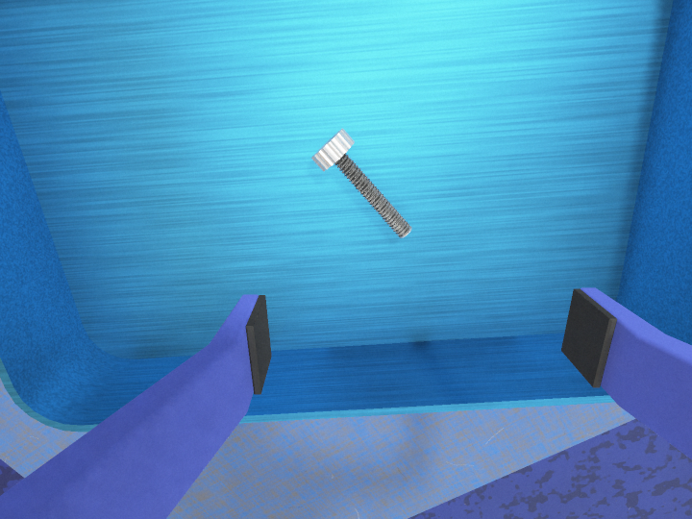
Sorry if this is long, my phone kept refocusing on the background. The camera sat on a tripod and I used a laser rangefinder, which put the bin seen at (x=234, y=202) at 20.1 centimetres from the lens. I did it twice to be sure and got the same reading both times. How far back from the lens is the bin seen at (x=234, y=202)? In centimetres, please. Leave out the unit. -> 20.1
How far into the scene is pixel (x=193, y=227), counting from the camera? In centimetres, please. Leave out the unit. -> 20.6
